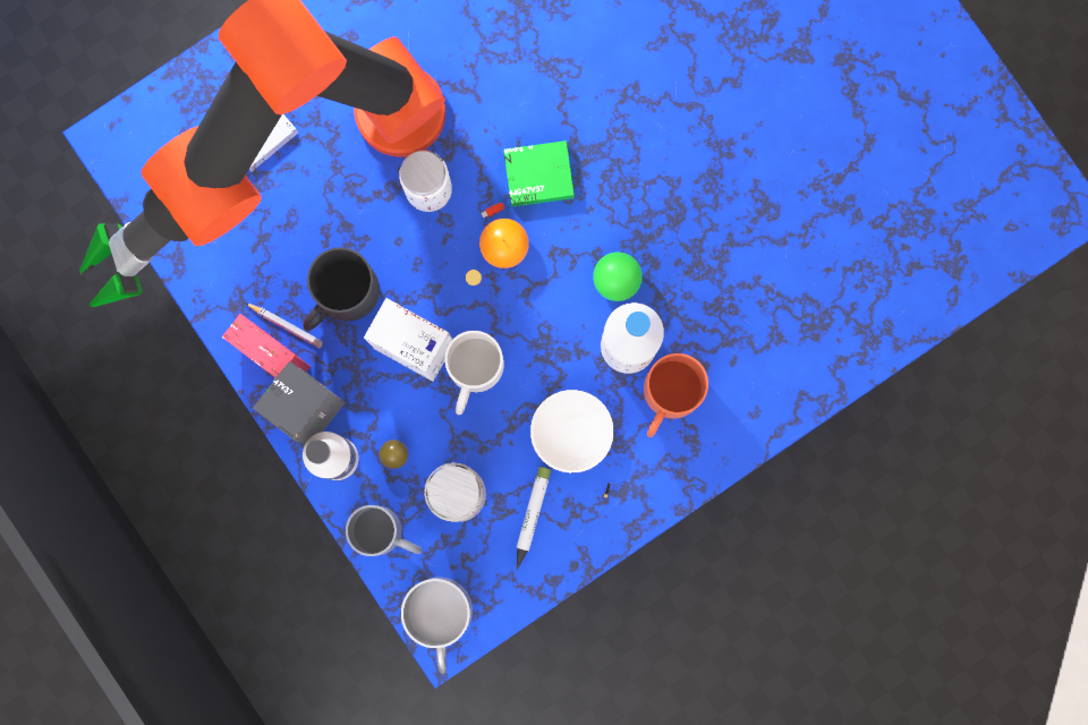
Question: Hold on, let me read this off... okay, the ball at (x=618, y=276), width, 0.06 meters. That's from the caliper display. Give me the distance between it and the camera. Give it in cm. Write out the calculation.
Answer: True span = 6.0 cm (given)
Edge pixels: (600, 293), (634, 259)
Span in the image = √((634 − 600)² + (293 − 259)²) = 48 px
Focal length ≈ 2030 px
Depth = focal length × true span / span in the image = 2030 × 6.0 / 48 = 253.8 cm
